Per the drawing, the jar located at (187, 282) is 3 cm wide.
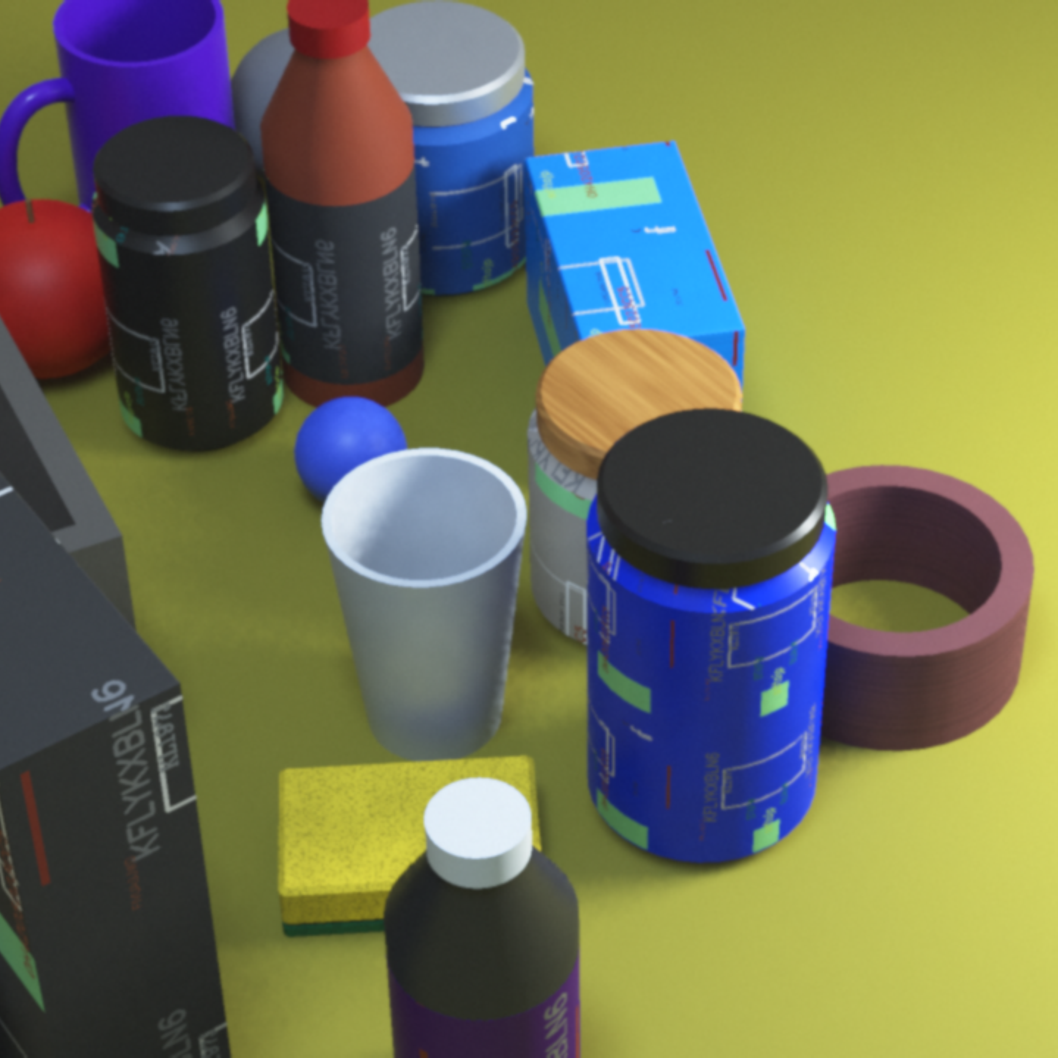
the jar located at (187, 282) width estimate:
3 cm.
